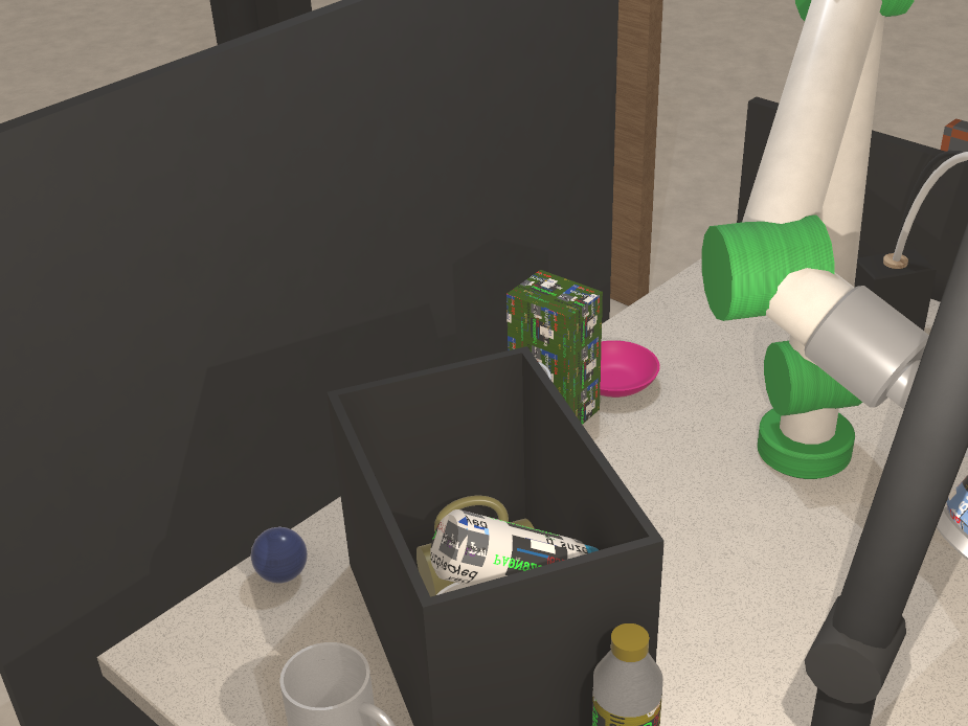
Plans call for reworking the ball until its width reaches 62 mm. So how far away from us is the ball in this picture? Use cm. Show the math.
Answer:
Physical size ≈ 5.6 cm
Endpoints: (259, 575), (299, 535)
Size in the image = sqrt((299 - 259)^2 + (575 - 535)^2) = 57 px
Focal length ≈ 1270 px
Distance = focal length * physical size / size in the image = 1270 * 5.6 / 57 = 124.8 cm
